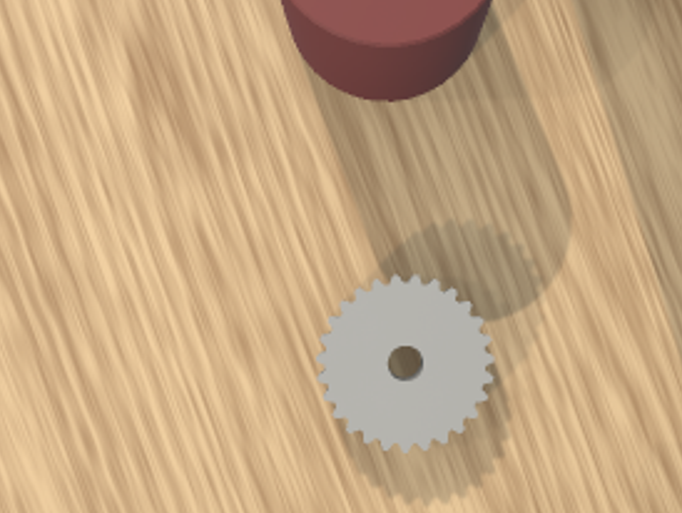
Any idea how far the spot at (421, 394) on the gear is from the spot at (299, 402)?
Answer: It comes to 0.032 m.
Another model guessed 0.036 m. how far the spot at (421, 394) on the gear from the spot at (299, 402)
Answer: About 0.032 m.
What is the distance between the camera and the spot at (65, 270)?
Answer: About 0.181 m.
